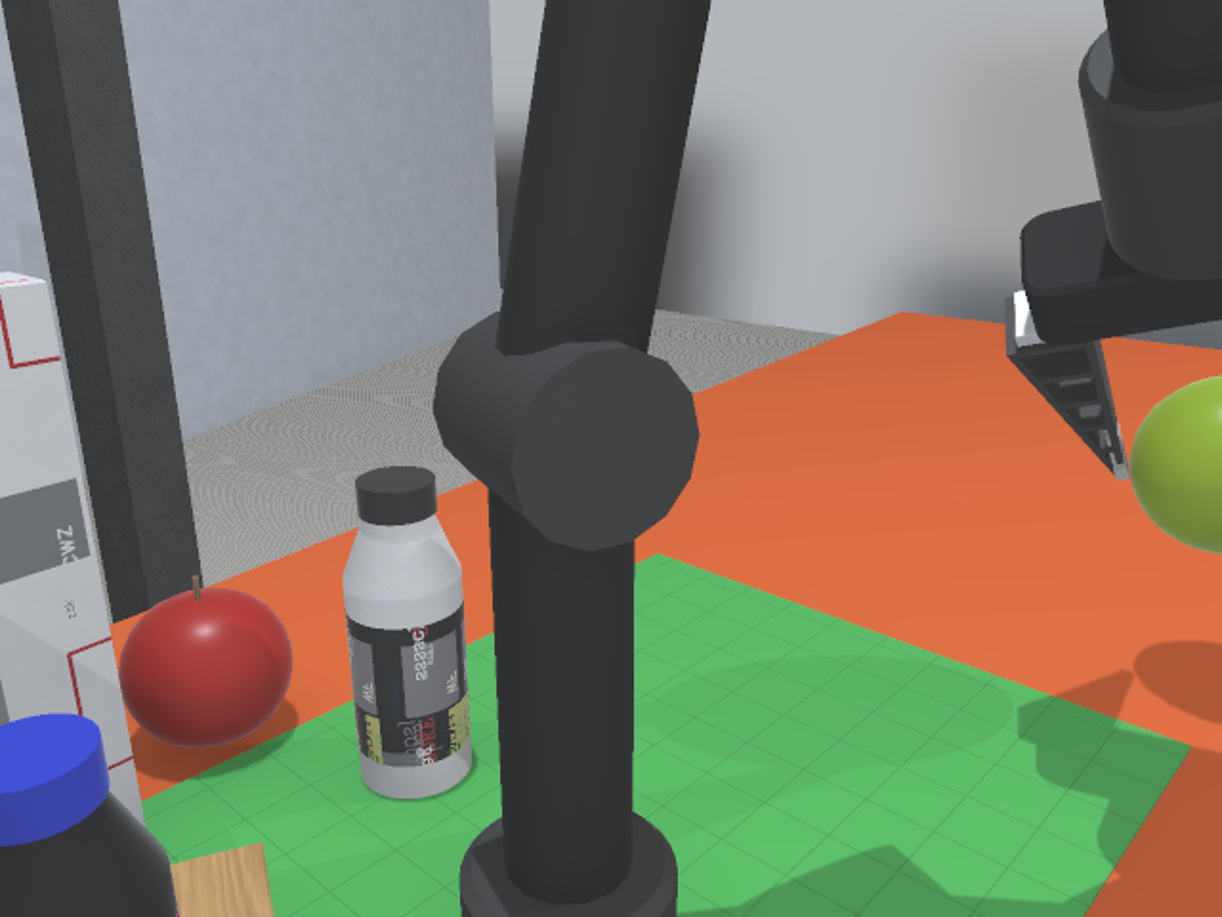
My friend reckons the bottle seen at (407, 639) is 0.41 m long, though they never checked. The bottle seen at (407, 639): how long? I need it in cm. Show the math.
Depth ≈ 40.5 cm
Edge pixels: (394, 466), (416, 798)
Apparent size = √((416 − 394)² + (798 − 466)²) = 333 px
Focal length ≈ 1030 px
True size = depth × apparent size / focal length = 40.5 × 333 / 1030 = 13.1 cm
